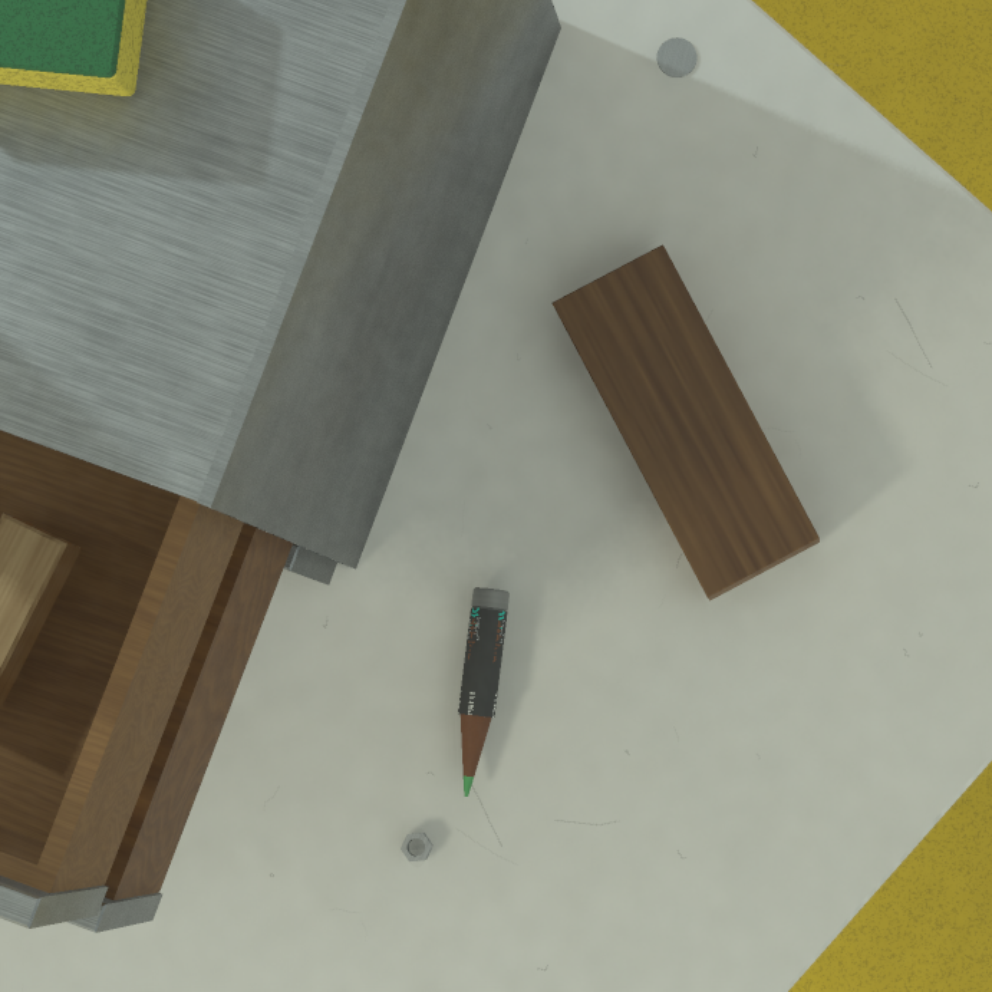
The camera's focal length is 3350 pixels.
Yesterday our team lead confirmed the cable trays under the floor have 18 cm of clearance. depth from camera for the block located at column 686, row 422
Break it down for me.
Real size ≈ 15.8 cm
Endpoints: (607, 274), (765, 571)
Size in pixels = √((765 − 607)² + (571 − 274)²) = 336 px
Distance = focal length × real size / size in pixels = 3350 × 15.8 / 336 = 157.5 cm
